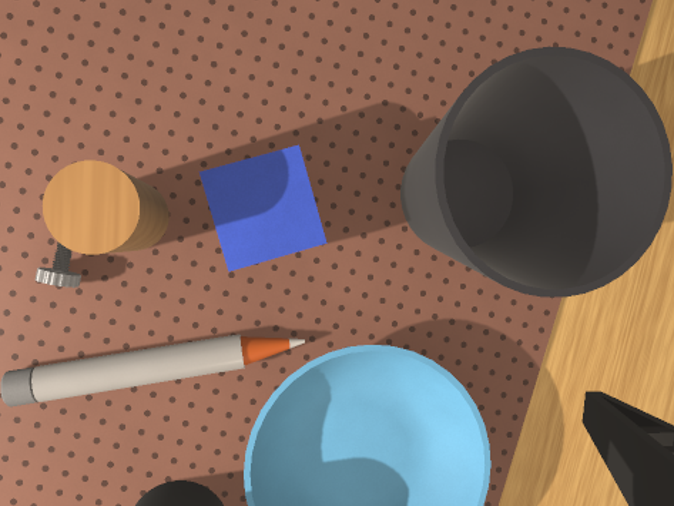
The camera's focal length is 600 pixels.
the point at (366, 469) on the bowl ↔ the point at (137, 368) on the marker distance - 125 millimeters.
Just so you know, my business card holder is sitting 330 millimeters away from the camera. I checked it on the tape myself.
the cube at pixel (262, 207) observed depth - 257 millimeters.
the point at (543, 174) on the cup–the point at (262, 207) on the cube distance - 134 millimeters.
